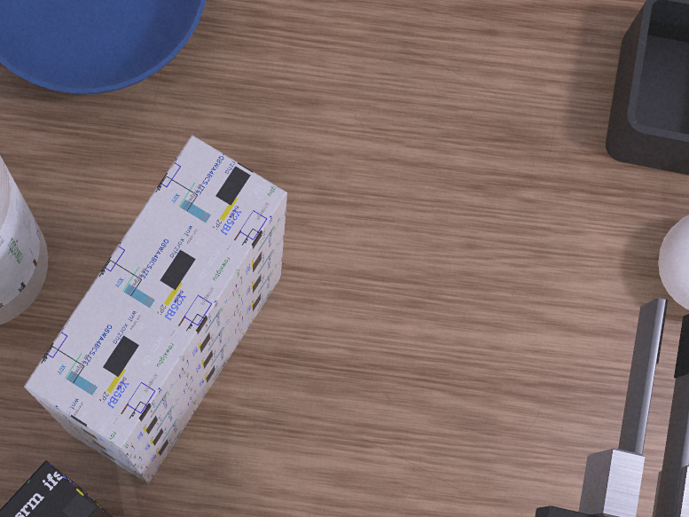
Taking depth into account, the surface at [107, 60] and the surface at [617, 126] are 335 mm apart.
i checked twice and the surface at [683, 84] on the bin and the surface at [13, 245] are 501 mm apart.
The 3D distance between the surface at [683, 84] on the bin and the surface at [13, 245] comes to 501 mm.
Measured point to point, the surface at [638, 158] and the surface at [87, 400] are 463 mm apart.
